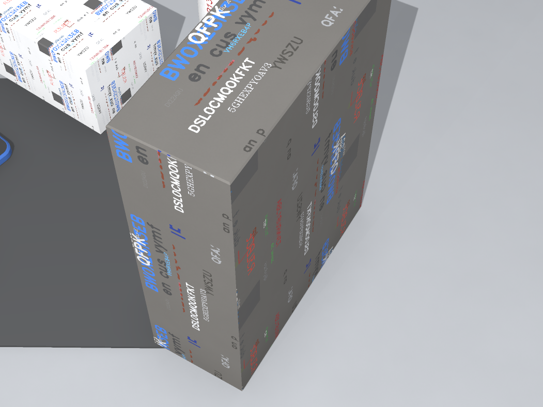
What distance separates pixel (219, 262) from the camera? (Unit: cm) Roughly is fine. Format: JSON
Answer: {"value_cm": 43}
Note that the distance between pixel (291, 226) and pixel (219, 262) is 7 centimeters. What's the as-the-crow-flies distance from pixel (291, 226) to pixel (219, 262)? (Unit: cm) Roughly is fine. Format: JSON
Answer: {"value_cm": 7}
